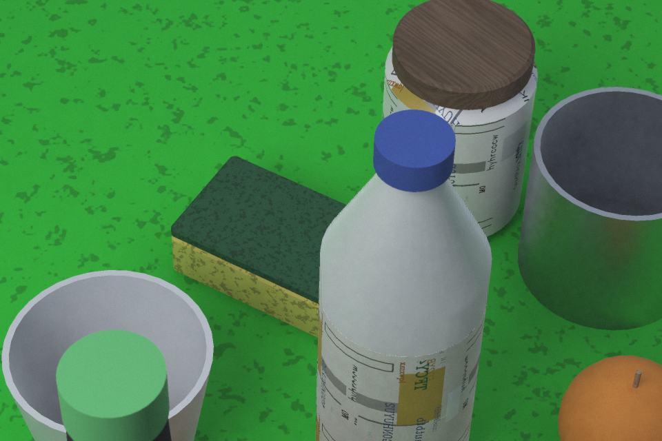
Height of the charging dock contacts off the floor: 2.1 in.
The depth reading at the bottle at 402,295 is 28 in.
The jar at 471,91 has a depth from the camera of 34 in.
